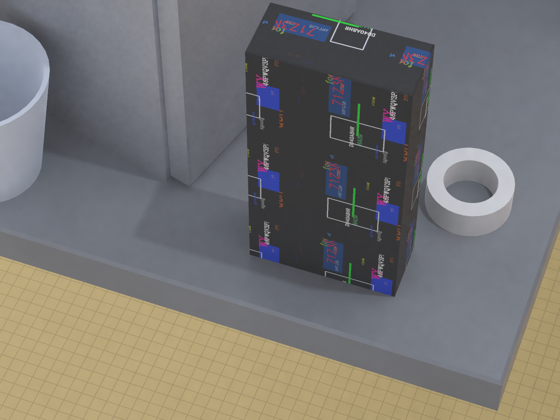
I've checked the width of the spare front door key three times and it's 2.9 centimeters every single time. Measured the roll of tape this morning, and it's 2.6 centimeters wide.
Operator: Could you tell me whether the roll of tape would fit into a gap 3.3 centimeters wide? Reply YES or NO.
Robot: YES
